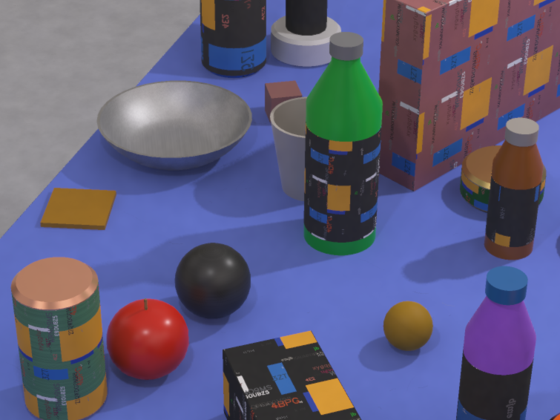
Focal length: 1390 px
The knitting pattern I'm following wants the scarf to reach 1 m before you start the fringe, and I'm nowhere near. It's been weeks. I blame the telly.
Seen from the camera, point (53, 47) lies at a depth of 3.405 m.
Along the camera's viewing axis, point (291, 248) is 1.324 m out.
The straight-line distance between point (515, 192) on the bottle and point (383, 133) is 0.187 m.
